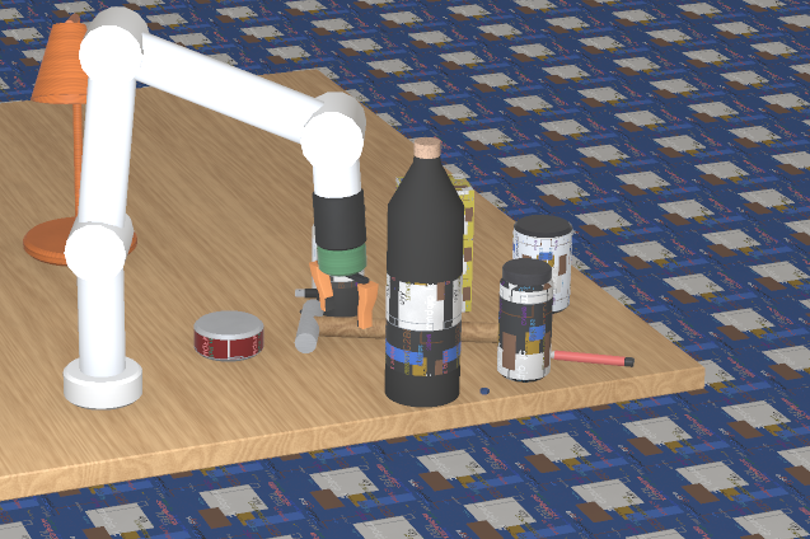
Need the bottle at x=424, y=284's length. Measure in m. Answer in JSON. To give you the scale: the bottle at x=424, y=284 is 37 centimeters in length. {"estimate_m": 0.37}
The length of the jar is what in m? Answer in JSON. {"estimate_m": 0.17}
